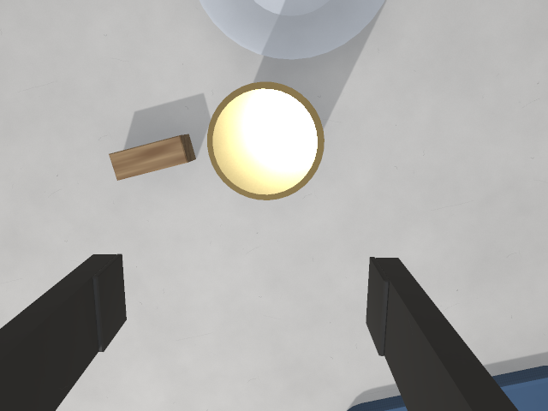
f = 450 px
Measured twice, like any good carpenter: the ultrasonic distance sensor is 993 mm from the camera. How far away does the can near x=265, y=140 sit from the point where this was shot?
246 mm.
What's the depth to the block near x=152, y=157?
344 mm.
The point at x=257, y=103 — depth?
242 mm.
